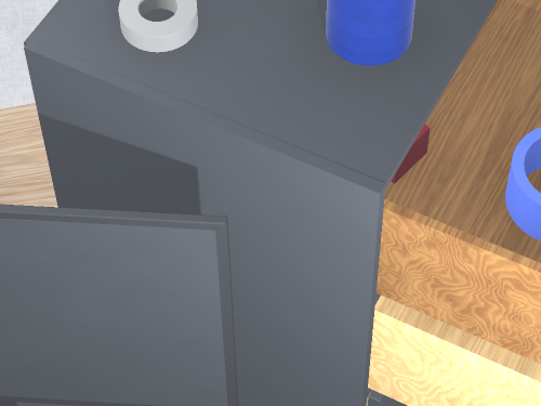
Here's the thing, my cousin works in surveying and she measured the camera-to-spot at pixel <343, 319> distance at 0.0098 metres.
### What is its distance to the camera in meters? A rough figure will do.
I think there's been a mix-up: it looks like 1.27 metres, not 0.0098 metres.

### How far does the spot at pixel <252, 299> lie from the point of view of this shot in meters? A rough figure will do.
Approx. 1.32 metres

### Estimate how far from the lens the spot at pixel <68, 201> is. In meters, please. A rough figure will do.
Approx. 1.35 metres

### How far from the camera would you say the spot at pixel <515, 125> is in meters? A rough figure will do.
Approx. 1.34 metres

